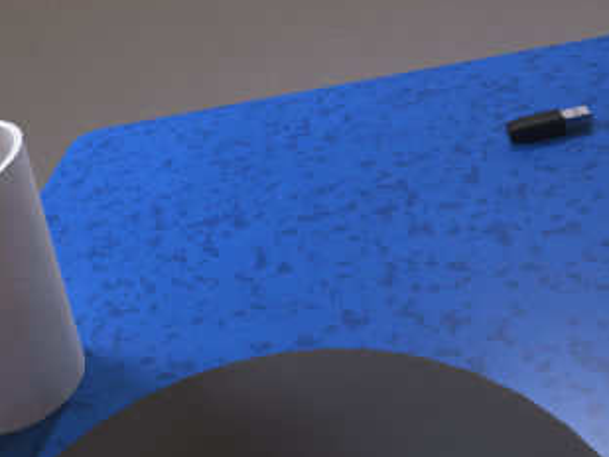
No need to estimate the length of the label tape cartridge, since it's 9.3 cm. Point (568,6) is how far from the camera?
271.3 cm

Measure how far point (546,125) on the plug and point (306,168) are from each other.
11.6 cm

